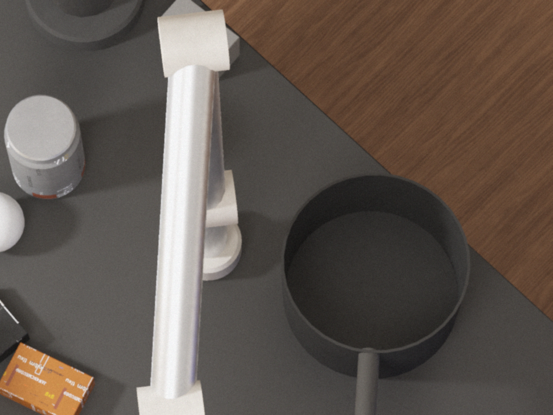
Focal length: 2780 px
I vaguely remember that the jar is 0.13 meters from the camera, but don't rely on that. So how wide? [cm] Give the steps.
Distance ≈ 299.4 cm
Opposite edges: (7, 153), (81, 140)
Apparent span = √((81 - 7)² + (153 - 140)²) = 75 px
True span = distance · apparent span / focal length = 299.4 · 75 / 2780 = 8.1 cm
